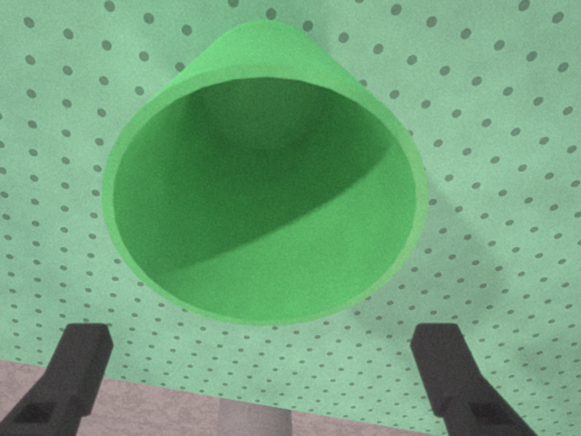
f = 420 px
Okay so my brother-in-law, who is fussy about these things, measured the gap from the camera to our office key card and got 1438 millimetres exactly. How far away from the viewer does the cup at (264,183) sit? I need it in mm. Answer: ~190 millimetres
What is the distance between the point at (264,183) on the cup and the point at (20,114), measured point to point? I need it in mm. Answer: ~124 millimetres
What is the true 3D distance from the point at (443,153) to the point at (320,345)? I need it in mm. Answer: ~167 millimetres
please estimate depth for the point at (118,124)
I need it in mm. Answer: ~200 millimetres
